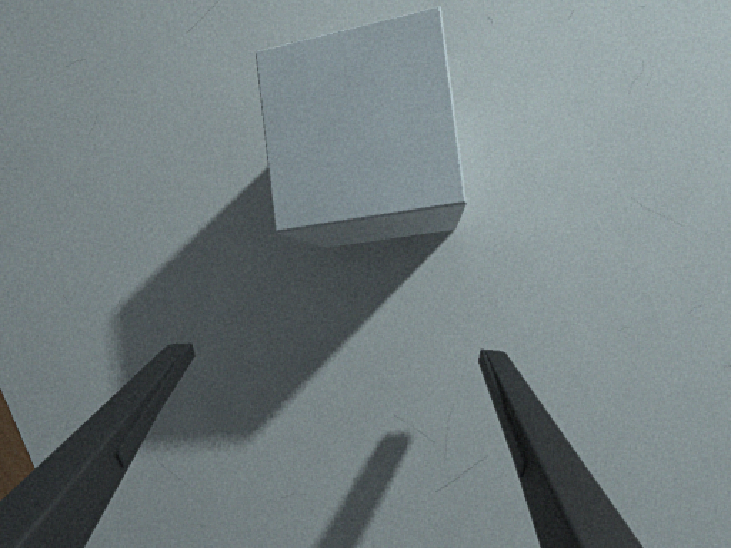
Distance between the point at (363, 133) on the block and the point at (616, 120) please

Approx. 8.7 cm.

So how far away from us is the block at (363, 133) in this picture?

Approx. 8.8 cm.

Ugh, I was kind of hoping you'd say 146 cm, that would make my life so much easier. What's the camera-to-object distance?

Approx. 8.8 cm.

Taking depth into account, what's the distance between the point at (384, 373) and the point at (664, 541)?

Approx. 9.8 cm.

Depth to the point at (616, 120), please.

Approx. 12 cm.

